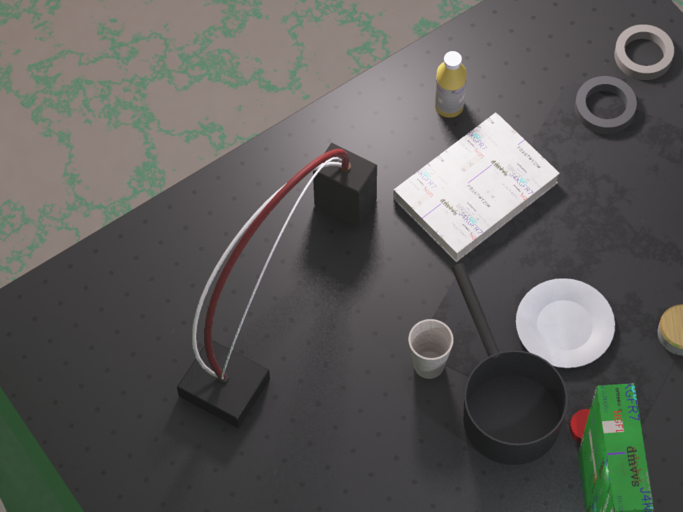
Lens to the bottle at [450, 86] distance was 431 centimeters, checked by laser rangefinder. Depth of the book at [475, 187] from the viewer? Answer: 429 centimeters
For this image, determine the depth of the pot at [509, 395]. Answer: 410 centimeters
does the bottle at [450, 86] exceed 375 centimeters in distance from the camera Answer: Yep
